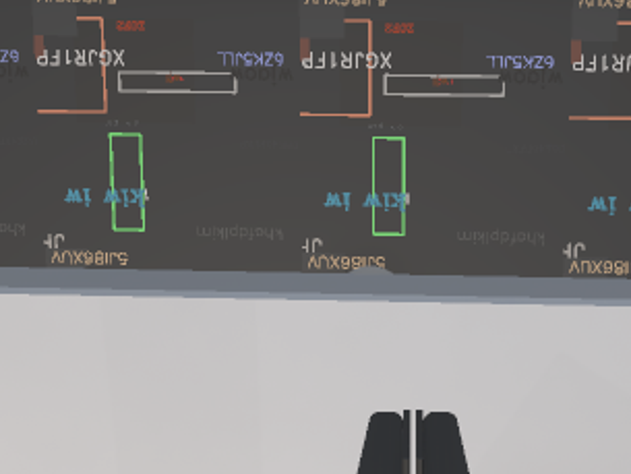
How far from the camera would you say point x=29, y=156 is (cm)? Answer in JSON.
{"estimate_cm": 111.9}
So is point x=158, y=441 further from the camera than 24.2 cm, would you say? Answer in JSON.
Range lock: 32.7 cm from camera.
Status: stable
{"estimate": true}
